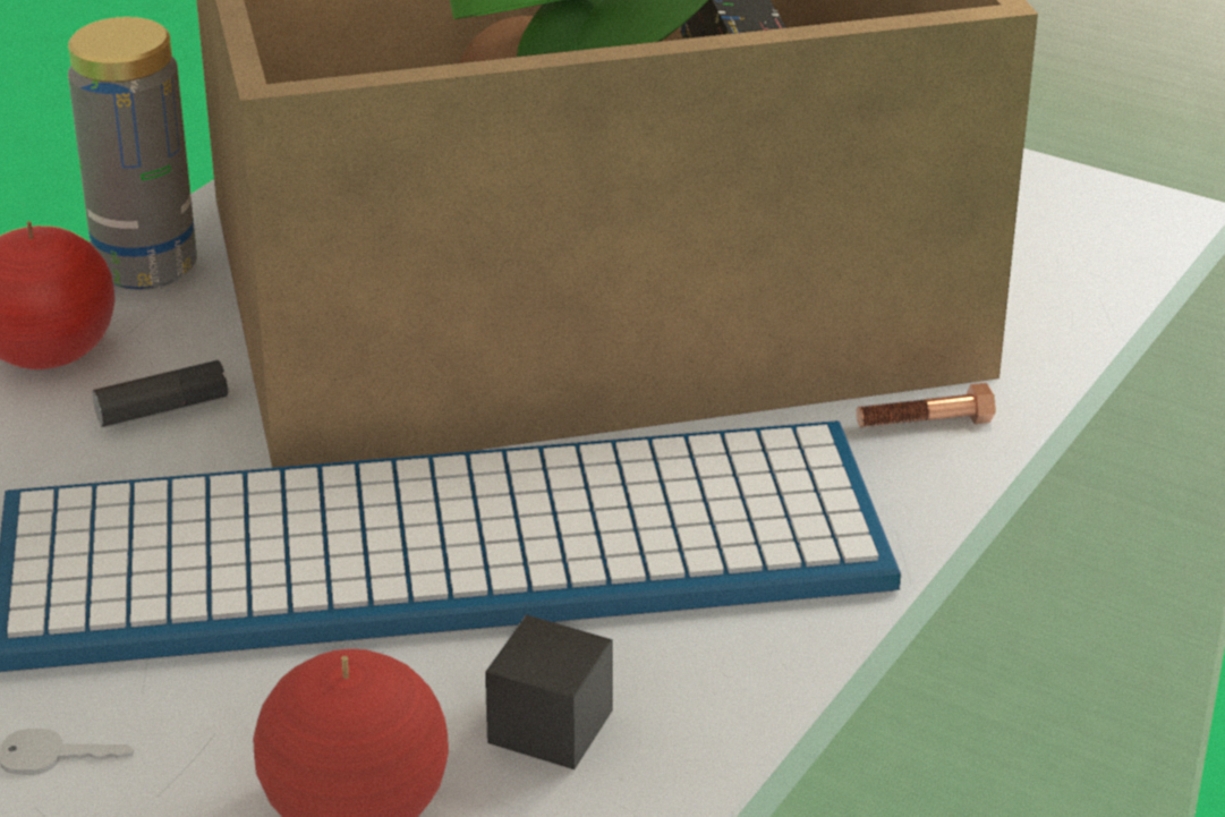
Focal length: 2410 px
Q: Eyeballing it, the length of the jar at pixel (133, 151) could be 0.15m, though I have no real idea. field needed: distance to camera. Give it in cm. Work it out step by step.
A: Actual size ≈ 15.8 cm
Edge pixels: (116, 18), (150, 288)
Size in pixels = √((150 − 116)² + (288 − 18)²) = 272 px
Distance from the camera = focal length × actual size ÷ size in pixels = 2410 × 15.8 ÷ 272 = 140.0 cm
